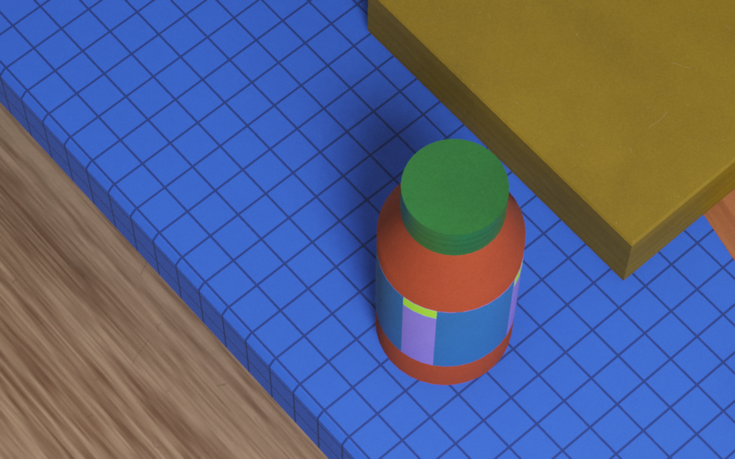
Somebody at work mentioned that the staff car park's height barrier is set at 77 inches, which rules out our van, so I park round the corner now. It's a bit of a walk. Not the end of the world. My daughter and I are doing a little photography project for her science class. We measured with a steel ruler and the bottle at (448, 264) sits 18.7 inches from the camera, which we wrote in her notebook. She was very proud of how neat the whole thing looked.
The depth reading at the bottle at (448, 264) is 18.7 inches.
